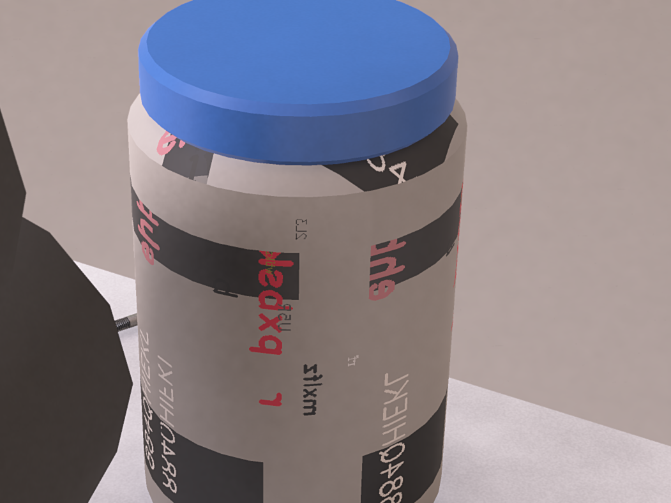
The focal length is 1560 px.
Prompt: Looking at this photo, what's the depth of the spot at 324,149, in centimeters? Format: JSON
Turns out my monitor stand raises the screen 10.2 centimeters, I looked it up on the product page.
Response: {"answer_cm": 34.1}

